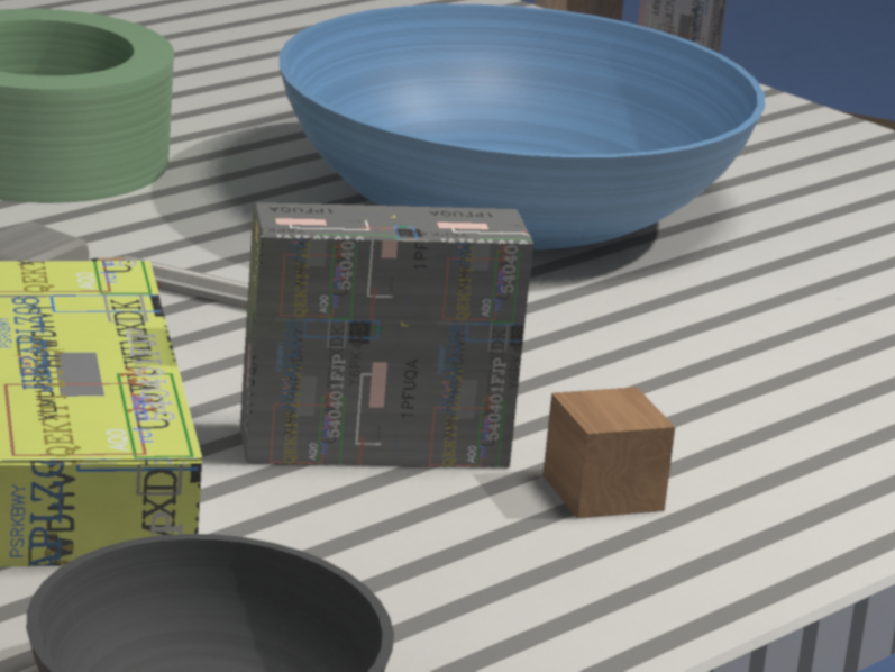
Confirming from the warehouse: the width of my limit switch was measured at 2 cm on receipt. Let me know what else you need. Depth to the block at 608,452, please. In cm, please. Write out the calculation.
True size ≈ 4.1 cm
Endpoints: (544, 457), (671, 448)
Size in the image = √((671 − 544)² + (457 − 448)²) = 127 px
Focal length ≈ 2500 px
Depth = focal length × true size / size in the image = 2500 × 4.1 / 127 = 80.7 cm
